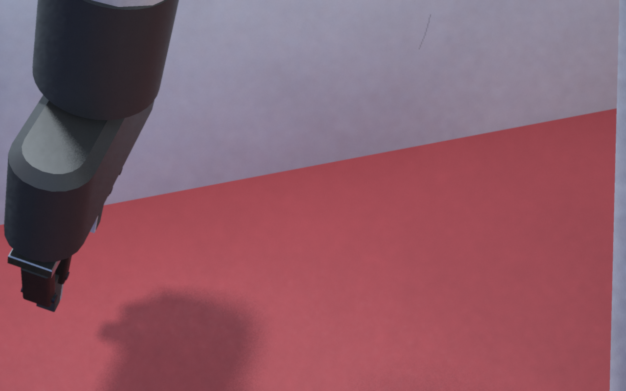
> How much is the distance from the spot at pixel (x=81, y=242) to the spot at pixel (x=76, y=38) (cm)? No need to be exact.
10
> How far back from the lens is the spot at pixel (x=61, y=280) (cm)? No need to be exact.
48
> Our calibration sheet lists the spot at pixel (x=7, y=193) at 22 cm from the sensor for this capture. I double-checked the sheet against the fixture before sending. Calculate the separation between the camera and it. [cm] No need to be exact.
22
